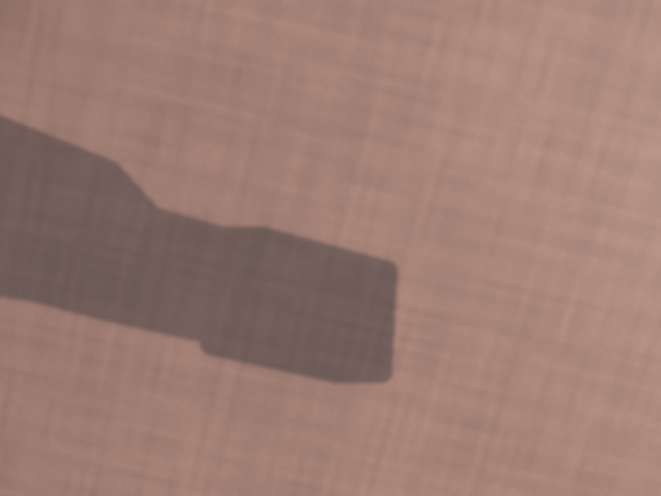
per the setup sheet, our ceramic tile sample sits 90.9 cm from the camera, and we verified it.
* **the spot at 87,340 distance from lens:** 15.7 cm
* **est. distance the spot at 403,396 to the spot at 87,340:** 5 cm
